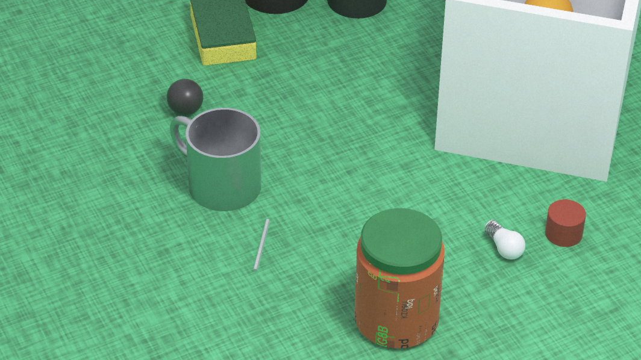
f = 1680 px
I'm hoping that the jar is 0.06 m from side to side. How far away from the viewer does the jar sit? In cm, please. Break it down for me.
Actual span ≈ 8.5 cm
Edges: (356, 276), (441, 280)
Span in the image = √((441 - 356)² + (280 - 276)²) = 85 px
Depth = focal length · actual span / span in the image = 1680 · 8.5 / 85 = 168.0 cm
